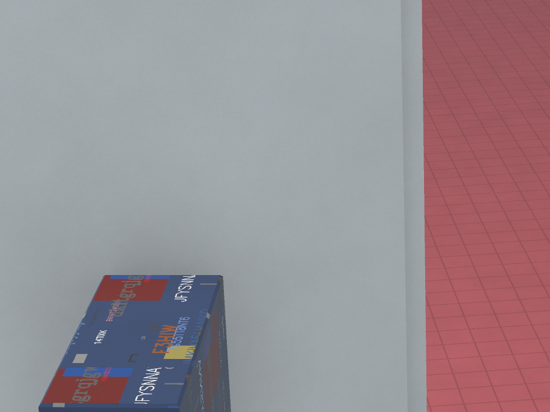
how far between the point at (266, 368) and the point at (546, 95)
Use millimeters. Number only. 2943
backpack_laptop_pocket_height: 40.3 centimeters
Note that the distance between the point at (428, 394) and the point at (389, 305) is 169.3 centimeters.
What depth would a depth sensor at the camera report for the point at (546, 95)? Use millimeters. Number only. 3422
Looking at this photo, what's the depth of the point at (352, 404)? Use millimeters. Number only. 555
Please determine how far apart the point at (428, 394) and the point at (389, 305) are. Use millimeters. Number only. 1693
